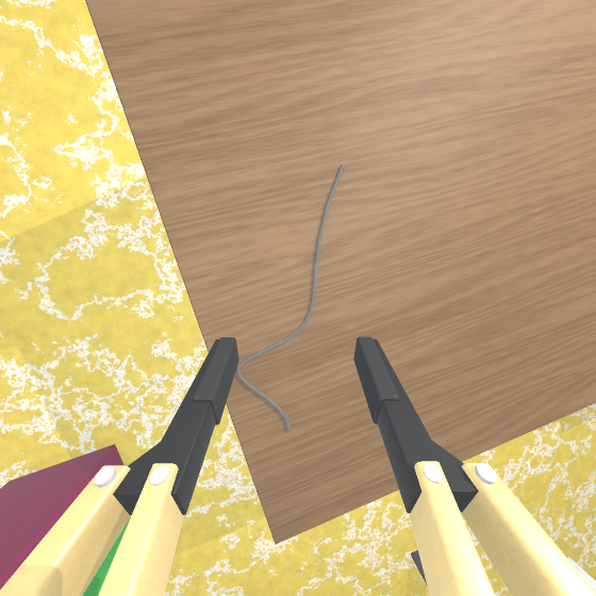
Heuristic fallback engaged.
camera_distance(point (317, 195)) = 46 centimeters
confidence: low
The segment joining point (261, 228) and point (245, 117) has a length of 15 centimeters.
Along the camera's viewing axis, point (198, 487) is 132 centimeters out.
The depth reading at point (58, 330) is 113 centimeters.
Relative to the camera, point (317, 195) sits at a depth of 35 centimeters.
